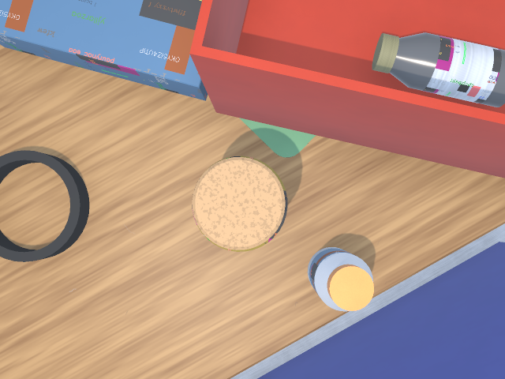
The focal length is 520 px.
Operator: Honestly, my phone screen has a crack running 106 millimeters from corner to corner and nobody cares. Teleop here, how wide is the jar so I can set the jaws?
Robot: 56 millimeters
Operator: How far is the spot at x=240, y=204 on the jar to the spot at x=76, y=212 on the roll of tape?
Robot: 180 millimeters
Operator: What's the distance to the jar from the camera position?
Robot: 310 millimeters
